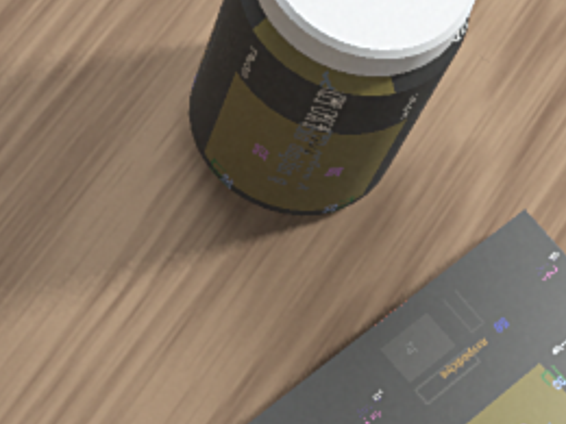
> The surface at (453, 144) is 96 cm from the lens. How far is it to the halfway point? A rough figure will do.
48 cm
